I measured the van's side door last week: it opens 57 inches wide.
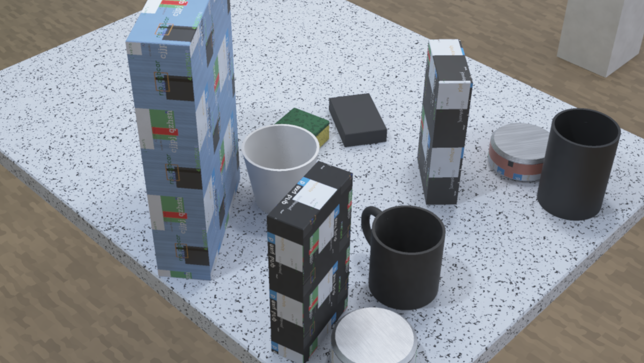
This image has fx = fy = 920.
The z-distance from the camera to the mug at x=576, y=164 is 41 inches.
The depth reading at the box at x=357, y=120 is 48 inches.
